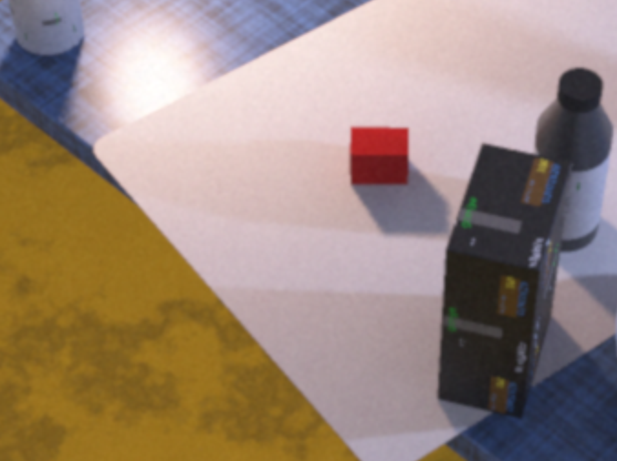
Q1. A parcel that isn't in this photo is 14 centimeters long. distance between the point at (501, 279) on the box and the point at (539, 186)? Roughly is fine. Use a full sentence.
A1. A straight line from the point at (501, 279) on the box to the point at (539, 186) would be 7 centimeters long.

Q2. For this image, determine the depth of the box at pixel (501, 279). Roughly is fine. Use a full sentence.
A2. The box at pixel (501, 279) is at a depth of 109 centimeters.

